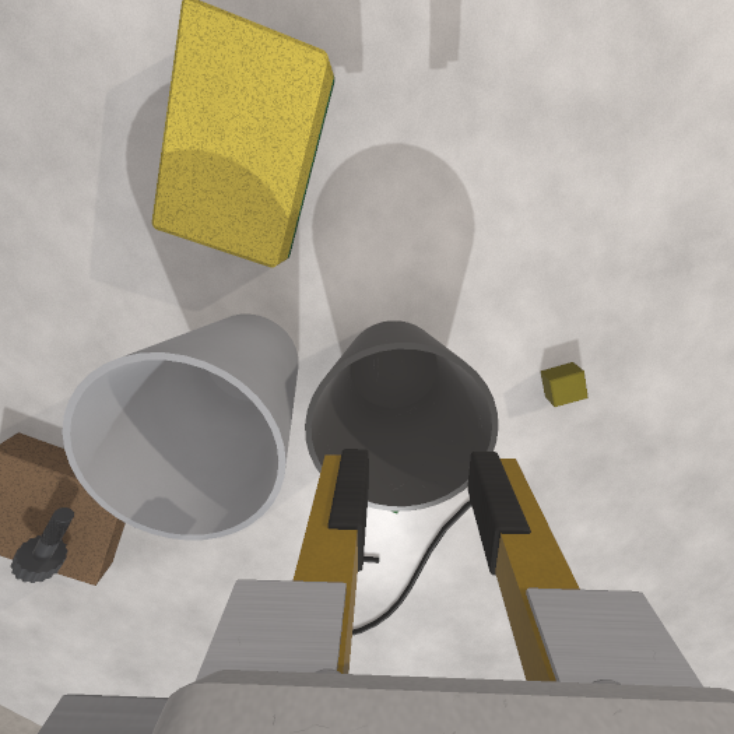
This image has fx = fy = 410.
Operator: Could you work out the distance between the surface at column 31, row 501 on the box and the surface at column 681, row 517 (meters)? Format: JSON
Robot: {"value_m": 0.476}
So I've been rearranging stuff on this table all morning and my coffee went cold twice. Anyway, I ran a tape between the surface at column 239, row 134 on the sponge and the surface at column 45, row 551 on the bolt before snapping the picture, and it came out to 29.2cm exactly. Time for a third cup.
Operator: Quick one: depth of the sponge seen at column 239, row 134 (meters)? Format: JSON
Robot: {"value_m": 0.188}
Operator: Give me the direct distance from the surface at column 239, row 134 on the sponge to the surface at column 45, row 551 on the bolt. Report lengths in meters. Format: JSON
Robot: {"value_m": 0.292}
